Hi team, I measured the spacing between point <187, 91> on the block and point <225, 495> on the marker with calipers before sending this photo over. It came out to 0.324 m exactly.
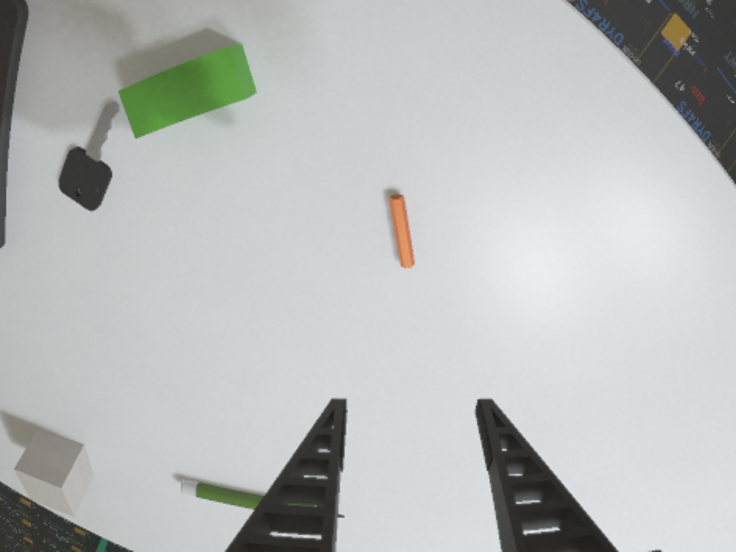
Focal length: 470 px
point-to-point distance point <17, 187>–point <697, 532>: 0.806 m.
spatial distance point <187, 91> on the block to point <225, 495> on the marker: 0.324 m.
